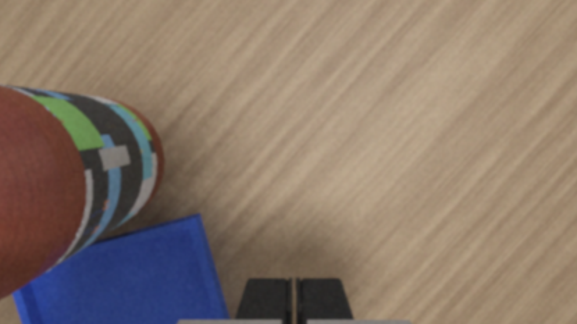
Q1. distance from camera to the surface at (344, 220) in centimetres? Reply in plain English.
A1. Relative to the camera, the surface at (344, 220) sits at a depth of 24 centimetres.

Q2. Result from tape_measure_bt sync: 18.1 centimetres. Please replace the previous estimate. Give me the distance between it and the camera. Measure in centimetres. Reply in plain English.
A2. The camera is separated from the surface at (344, 220) by 18.1 centimetres.

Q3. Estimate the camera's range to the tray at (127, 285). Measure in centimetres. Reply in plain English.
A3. The distance from the camera to the tray at (127, 285) is 18 centimetres.

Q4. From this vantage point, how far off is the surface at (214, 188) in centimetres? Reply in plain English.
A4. The distance from the camera to the surface at (214, 188) is 17.9 centimetres.

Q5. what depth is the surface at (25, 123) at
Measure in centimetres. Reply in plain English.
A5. The camera depth at the surface at (25, 123) is 9.3 centimetres.

